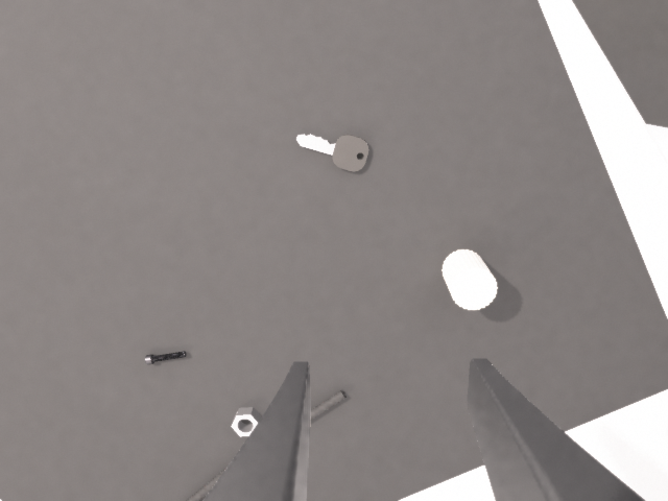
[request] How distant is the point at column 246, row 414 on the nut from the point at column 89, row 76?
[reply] 21.9 centimeters
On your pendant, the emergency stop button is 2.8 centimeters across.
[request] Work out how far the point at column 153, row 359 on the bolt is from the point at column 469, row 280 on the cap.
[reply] 19.8 centimeters
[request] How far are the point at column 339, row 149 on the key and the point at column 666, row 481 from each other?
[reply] 31.1 centimeters
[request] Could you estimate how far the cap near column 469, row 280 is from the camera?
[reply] 28.8 centimeters
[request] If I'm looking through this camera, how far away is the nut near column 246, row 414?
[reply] 34.6 centimeters
